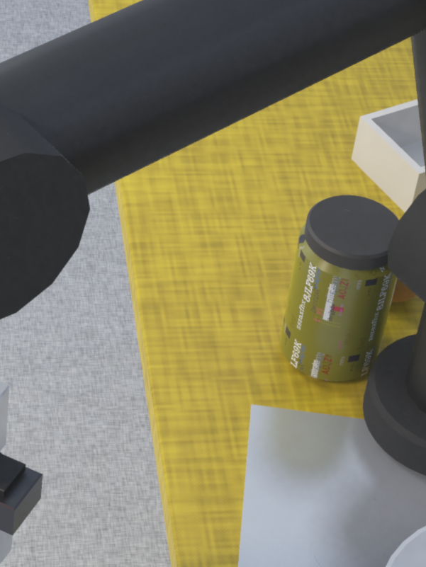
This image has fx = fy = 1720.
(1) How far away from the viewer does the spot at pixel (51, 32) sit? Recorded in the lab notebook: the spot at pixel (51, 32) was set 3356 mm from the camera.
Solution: 3356 mm
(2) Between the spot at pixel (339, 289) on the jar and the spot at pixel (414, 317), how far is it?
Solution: approx. 169 mm
